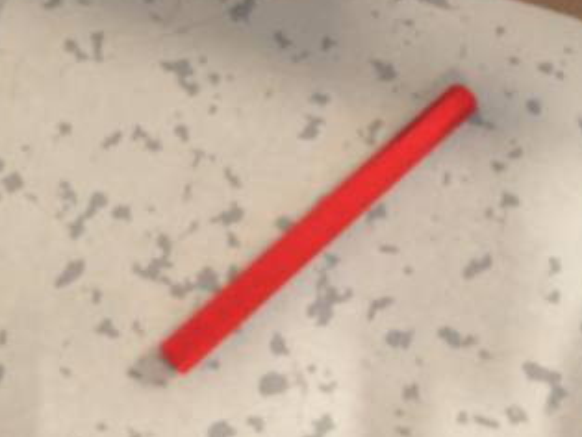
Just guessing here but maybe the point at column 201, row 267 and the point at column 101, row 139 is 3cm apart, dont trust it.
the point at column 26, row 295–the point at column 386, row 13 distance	8.1cm
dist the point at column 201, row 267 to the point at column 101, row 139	2.8cm
